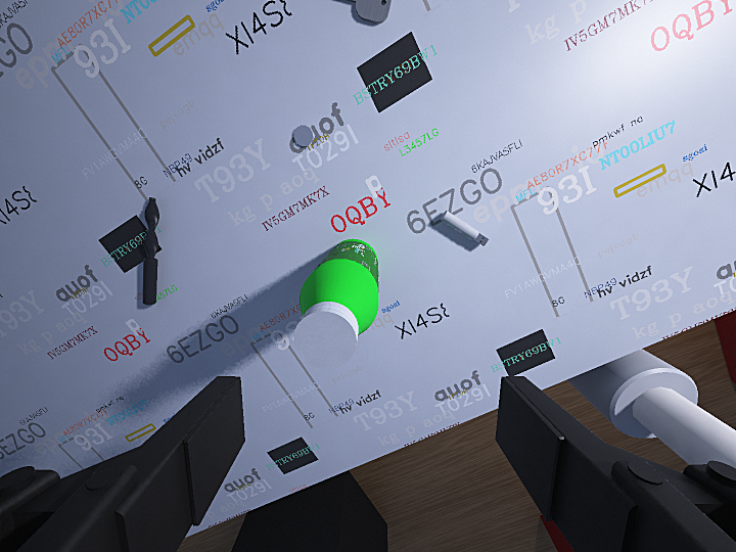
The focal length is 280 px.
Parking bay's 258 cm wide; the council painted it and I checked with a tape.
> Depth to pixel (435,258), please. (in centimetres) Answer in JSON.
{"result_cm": 28.9}
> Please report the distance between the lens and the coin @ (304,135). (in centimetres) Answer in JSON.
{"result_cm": 26}
